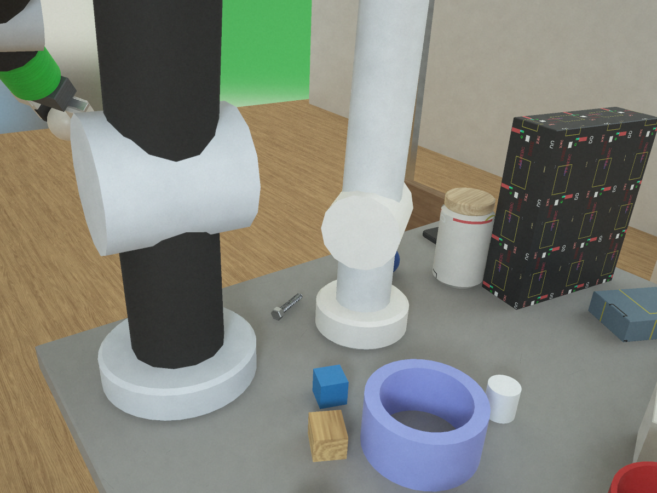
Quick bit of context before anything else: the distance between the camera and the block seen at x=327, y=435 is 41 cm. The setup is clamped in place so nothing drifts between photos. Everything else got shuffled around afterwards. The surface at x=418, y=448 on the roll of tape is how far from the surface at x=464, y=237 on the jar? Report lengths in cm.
Straight line: 29.2 cm.
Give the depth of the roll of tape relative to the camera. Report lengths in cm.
38 cm.
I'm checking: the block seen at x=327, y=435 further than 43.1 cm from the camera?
Nope.
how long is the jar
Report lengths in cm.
It's 11.3 cm long.
